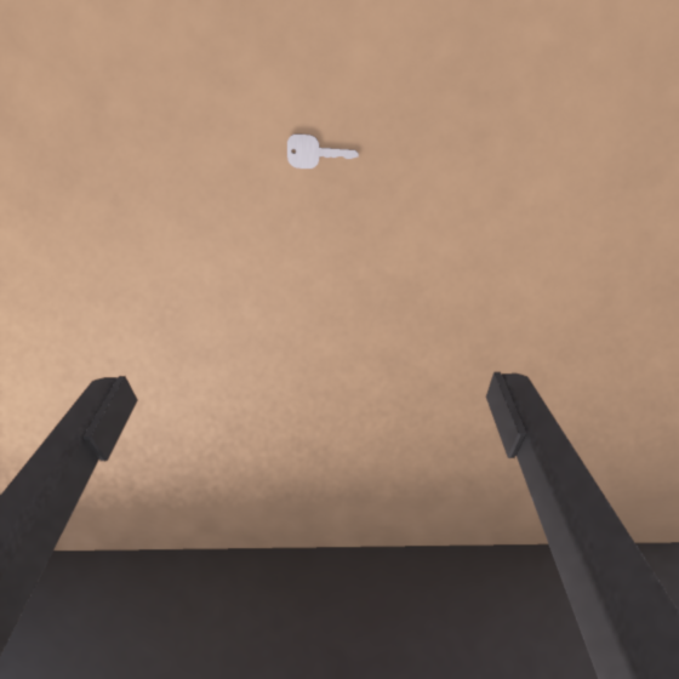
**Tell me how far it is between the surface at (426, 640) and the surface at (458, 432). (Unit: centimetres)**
39 cm

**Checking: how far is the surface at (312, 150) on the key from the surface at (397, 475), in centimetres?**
48.3 cm

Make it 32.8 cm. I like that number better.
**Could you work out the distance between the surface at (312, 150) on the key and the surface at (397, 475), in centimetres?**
48.3 cm

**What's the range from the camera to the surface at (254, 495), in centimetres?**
67.6 cm

